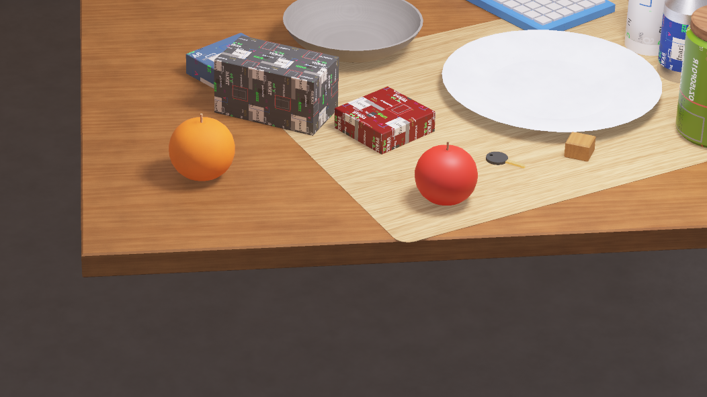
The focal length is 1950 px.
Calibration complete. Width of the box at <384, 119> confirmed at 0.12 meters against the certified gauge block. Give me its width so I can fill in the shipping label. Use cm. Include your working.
True size = 12.0 cm (given)
So the width is 12.0 cm.
